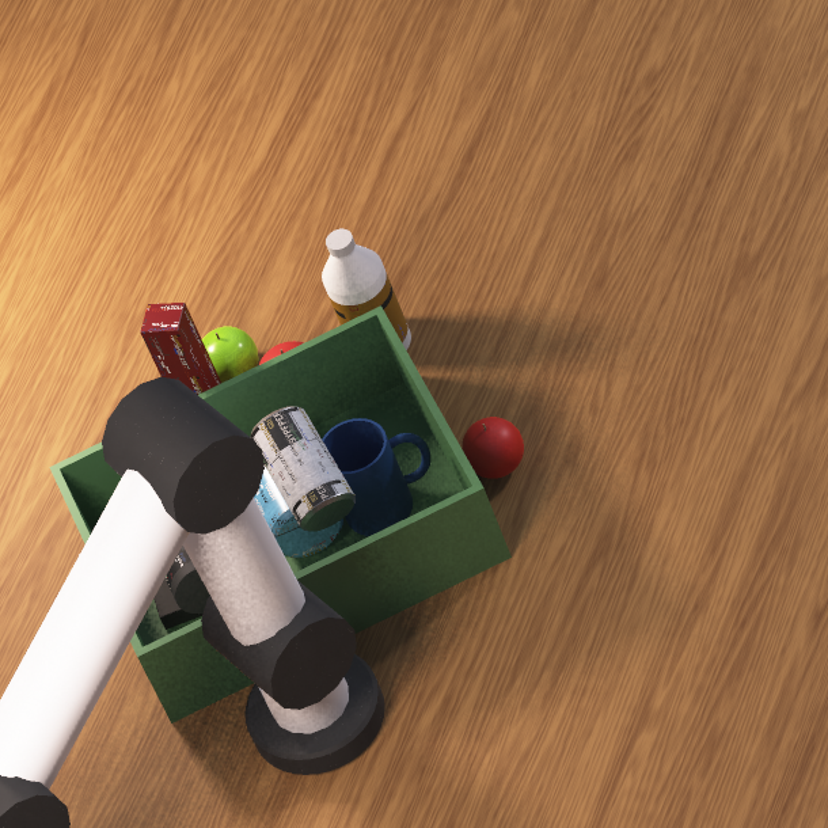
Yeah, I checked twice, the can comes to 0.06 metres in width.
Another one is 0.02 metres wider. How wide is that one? That would be 0.08 metres.
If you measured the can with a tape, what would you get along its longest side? 0.12 metres.
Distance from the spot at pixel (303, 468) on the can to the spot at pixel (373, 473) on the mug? It comes to 0.09 metres.
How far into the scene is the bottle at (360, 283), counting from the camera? The depth is 4.59 metres.
